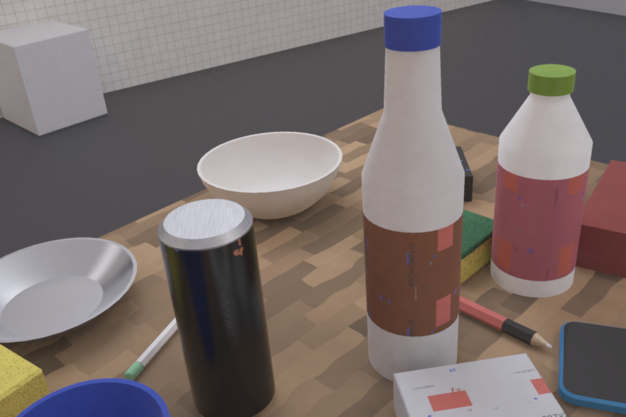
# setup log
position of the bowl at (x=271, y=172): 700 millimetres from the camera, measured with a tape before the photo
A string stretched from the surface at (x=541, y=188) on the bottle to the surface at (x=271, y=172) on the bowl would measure 318 millimetres.
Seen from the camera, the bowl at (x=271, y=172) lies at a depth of 700 millimetres.
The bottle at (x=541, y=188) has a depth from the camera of 456 millimetres.
